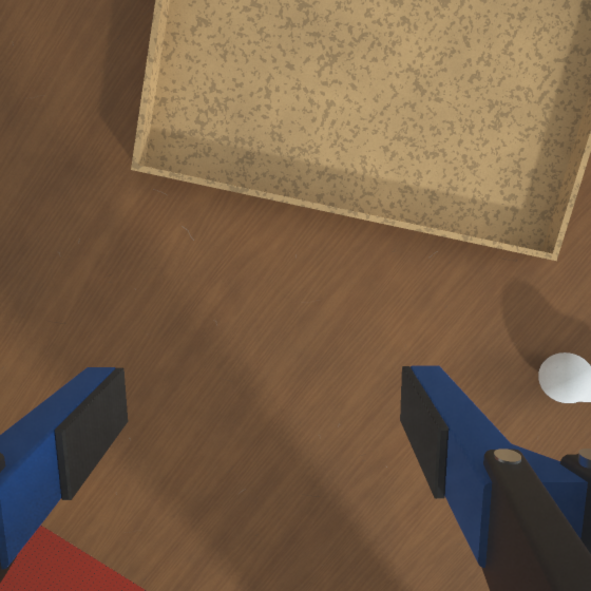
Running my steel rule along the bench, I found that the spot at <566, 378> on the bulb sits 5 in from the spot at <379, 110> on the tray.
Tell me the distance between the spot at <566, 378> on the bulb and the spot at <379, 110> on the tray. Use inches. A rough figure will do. 5 in
